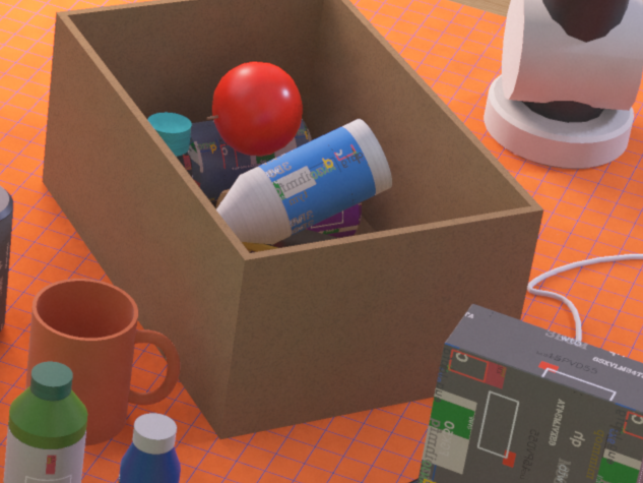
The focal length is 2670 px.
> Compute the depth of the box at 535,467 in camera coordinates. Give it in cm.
189cm
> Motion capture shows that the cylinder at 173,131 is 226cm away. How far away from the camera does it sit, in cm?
226cm
